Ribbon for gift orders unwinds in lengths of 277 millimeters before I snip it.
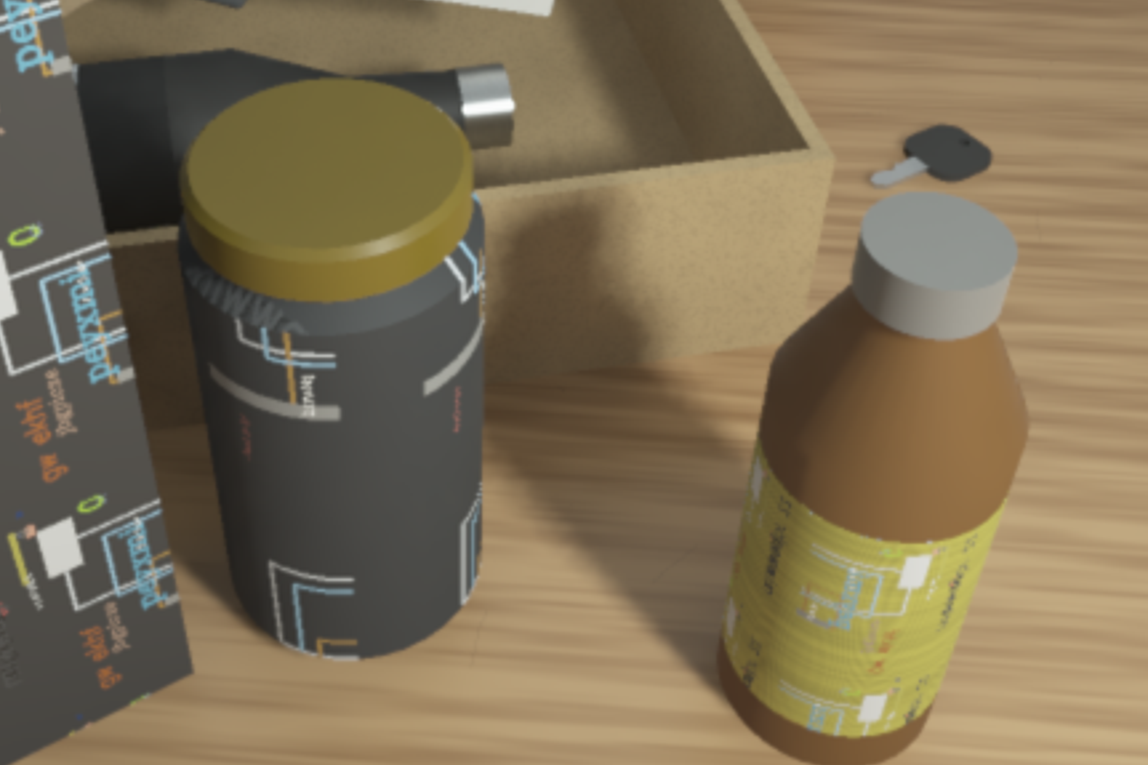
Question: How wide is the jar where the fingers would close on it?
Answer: Around 65 millimeters.

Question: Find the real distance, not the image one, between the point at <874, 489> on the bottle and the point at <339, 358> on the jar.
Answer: Around 114 millimeters.

